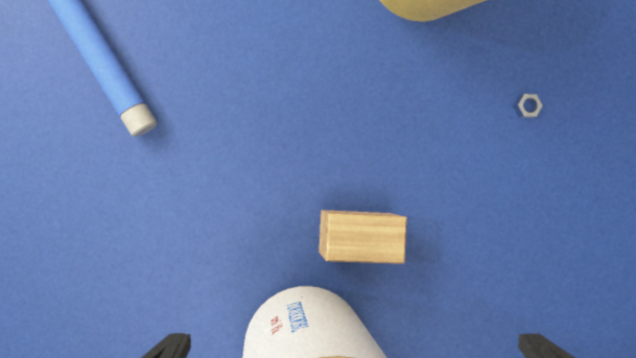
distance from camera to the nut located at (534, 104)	297mm
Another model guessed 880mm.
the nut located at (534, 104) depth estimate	297mm
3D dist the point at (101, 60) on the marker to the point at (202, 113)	56mm
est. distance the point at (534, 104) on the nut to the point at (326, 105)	122mm
